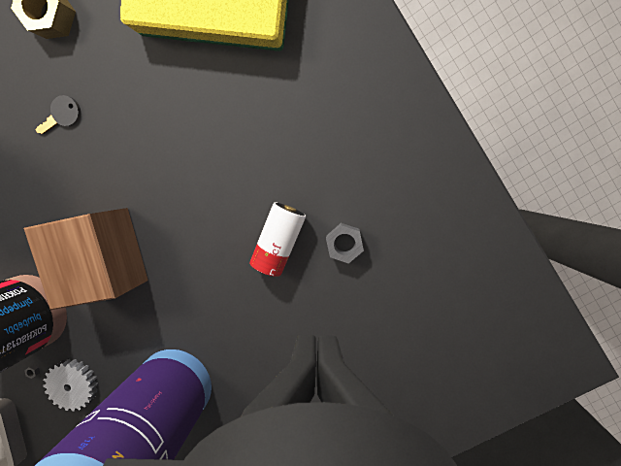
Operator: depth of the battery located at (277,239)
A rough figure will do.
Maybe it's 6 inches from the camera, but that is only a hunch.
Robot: 10 inches
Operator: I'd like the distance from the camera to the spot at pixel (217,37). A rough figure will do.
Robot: 10 inches
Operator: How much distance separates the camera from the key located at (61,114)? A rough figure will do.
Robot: 11 inches
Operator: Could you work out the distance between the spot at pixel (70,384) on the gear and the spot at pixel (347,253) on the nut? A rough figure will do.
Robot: 11 inches
